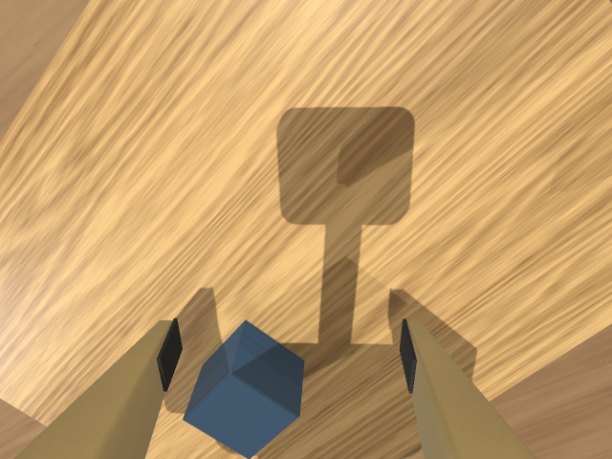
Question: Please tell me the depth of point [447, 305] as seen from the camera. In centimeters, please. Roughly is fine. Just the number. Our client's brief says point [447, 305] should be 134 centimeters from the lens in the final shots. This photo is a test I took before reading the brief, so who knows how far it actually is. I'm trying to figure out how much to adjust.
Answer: 21

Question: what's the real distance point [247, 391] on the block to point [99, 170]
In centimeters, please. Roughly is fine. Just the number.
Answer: 11

